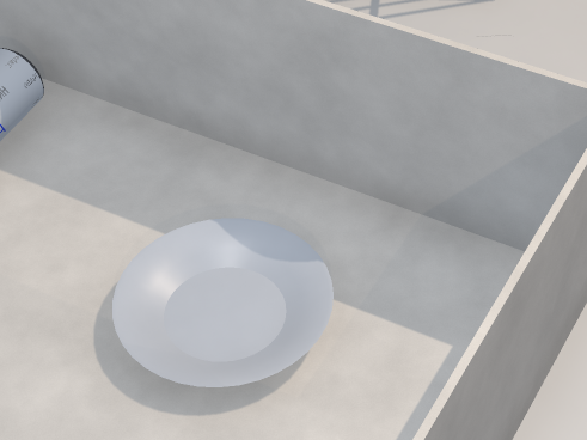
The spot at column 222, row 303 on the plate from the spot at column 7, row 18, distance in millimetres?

That's roughly 314 mm.

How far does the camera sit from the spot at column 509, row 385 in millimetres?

About 896 mm from the camera.

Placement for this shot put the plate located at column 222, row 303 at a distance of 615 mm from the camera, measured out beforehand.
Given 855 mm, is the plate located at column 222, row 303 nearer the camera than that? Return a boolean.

true

